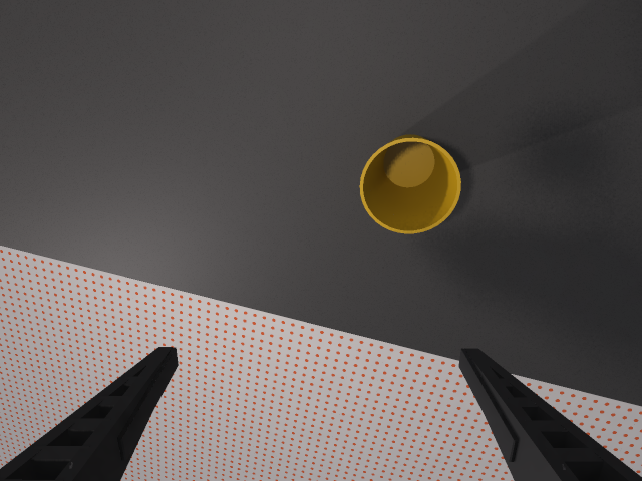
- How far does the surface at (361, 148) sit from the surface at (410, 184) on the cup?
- 6.9 cm
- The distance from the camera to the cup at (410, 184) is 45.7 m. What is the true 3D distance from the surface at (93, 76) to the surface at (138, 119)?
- 7 cm
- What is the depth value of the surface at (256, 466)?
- 208.7 cm
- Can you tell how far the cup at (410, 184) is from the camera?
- About 45.7 cm, going by the photo. Is 45.7 m a typo?
